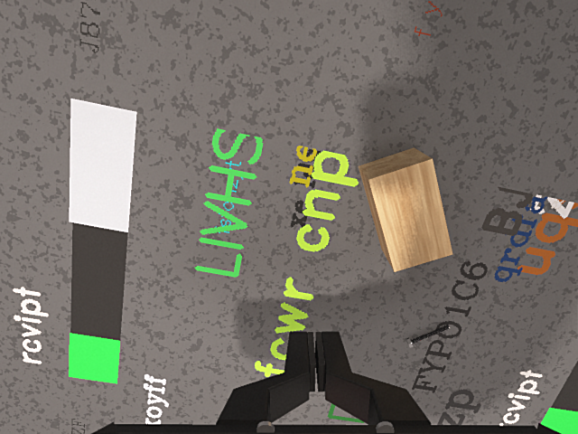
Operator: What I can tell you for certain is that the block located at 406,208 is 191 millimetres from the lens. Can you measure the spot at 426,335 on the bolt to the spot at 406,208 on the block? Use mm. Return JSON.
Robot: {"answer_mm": 100}
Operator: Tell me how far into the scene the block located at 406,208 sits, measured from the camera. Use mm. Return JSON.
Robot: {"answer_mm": 191}
